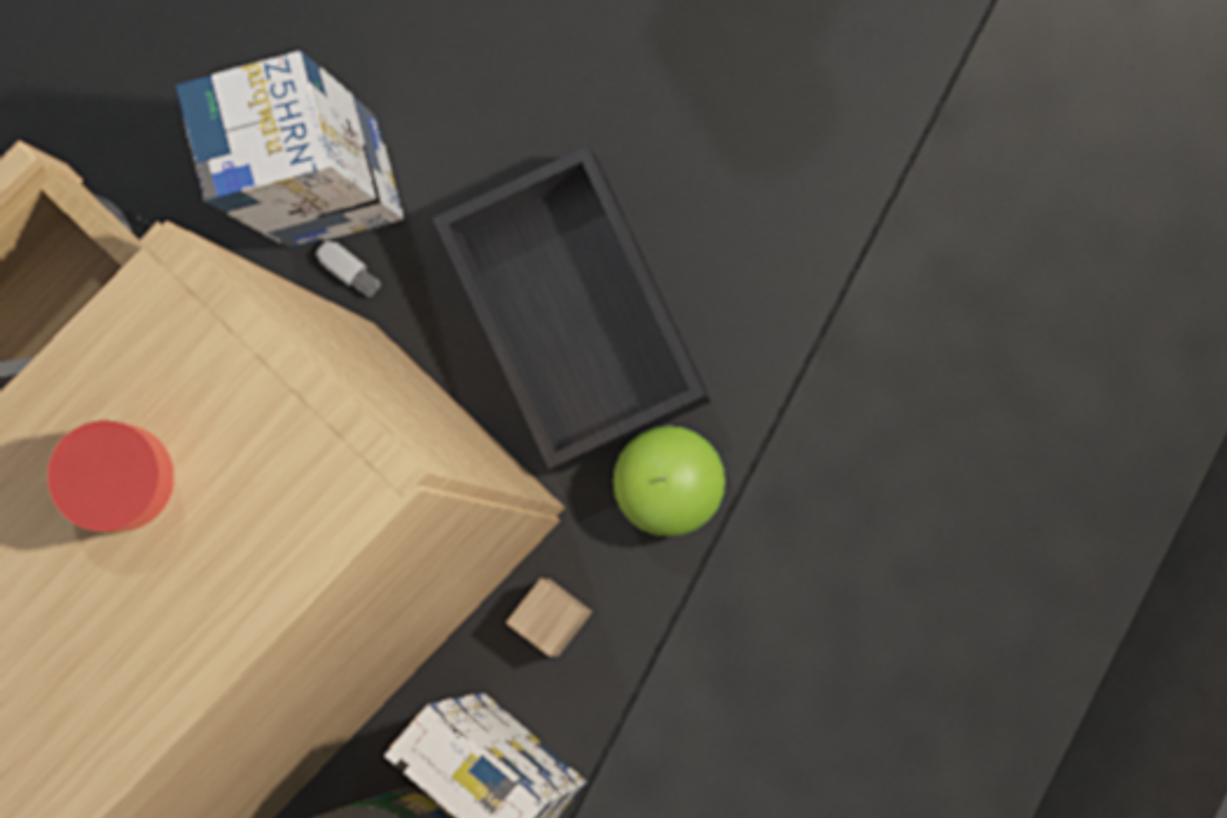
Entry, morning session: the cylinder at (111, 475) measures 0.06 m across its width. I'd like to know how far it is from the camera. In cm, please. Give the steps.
True size ≈ 6.0 cm (from the question)
Edges: (47, 476), (174, 476)
Size in pixels = 174 - 47 = 127 px
Focal length ≈ 2620 px
Distance = focal length · true size / size in pixels = 2620 · 6.0 / 127 = 123.8 cm
